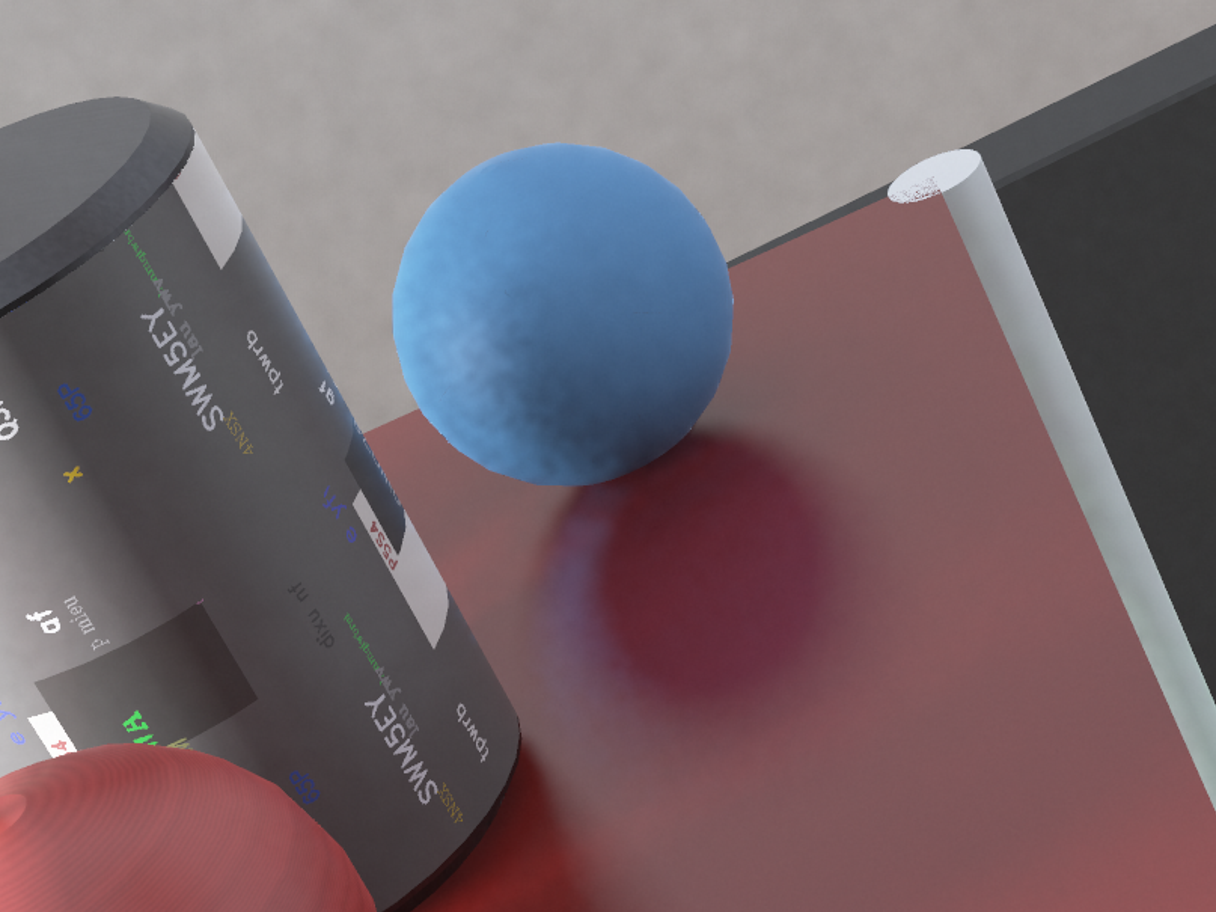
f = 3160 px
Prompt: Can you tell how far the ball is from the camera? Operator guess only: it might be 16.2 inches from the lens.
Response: It's about 19.5 inches away.

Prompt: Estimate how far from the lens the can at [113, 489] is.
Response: Depth: 15.9 inches.

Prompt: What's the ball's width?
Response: I'd put it at 2.2 inches.

